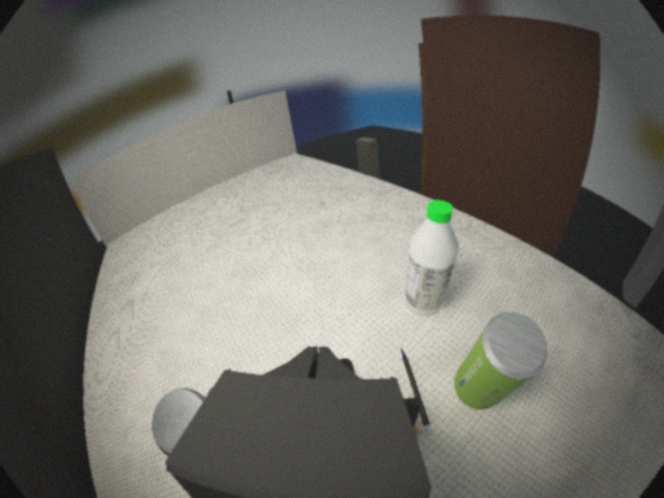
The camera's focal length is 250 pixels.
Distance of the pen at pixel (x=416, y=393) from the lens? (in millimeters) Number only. 243
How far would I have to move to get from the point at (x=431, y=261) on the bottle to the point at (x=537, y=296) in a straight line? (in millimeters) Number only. 250
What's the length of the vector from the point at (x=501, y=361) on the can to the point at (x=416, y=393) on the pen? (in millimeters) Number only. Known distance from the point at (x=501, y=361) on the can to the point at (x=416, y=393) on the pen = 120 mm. 120
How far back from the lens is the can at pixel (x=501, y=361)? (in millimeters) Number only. 161
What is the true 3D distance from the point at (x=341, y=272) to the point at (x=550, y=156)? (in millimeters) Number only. 1068
